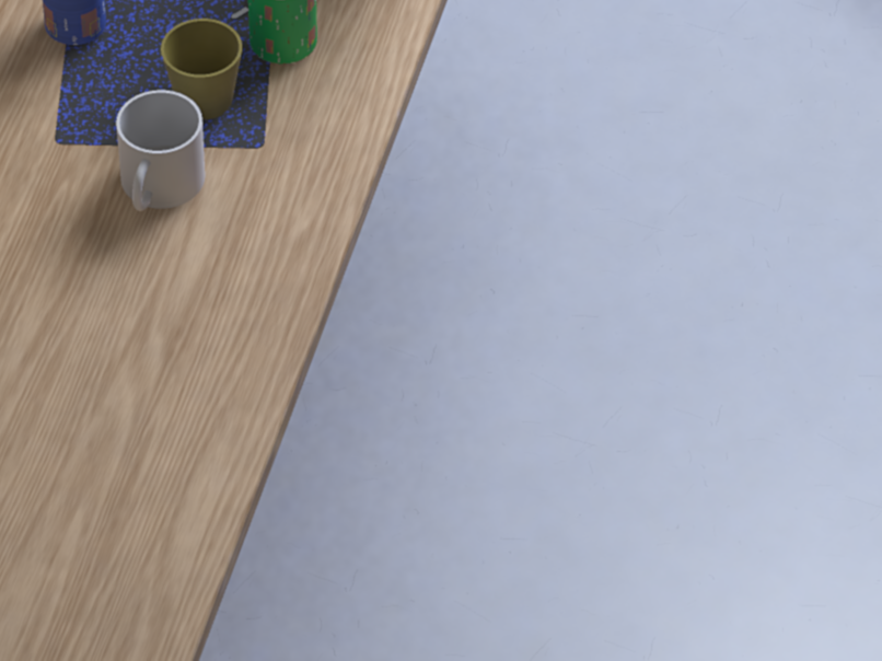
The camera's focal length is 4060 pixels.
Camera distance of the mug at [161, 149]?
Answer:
4.35 metres
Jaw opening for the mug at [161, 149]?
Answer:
0.09 metres
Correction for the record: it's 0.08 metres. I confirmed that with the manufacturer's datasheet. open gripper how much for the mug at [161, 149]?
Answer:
0.08 metres
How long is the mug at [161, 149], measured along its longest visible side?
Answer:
0.11 metres
